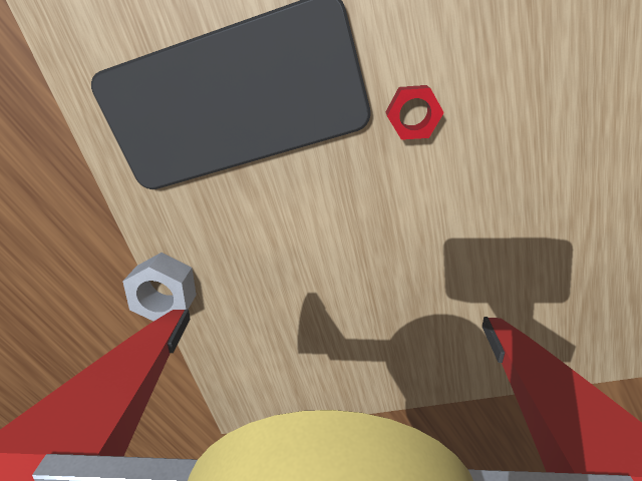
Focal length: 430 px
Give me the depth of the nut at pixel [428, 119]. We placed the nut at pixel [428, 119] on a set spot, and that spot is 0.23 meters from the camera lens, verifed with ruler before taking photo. 0.23 meters
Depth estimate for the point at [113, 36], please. 0.231 meters
